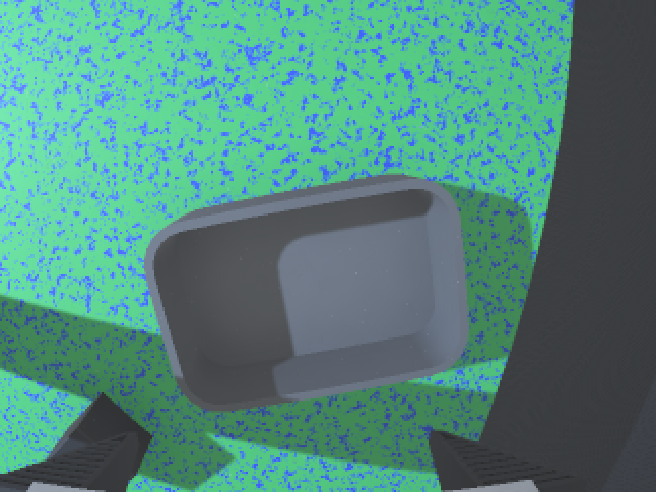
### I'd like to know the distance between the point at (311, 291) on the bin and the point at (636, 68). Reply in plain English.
I get 1505 mm.

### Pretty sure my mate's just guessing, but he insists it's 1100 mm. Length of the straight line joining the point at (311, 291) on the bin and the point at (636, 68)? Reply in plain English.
I get 1505 mm.

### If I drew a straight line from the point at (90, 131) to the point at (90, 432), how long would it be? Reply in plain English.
That's roughly 218 mm.

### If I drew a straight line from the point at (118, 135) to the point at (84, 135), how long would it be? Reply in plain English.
27 mm or so.

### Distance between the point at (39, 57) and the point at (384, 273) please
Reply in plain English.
Looks like 302 mm.

